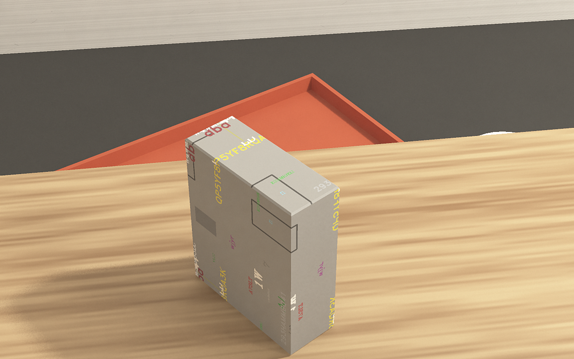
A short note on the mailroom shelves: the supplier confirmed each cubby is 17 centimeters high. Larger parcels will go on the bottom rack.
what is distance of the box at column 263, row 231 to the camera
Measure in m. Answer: Around 0.438 m
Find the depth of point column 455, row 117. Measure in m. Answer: Around 1.049 m
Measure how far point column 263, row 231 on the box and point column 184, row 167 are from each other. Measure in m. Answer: Around 0.157 m
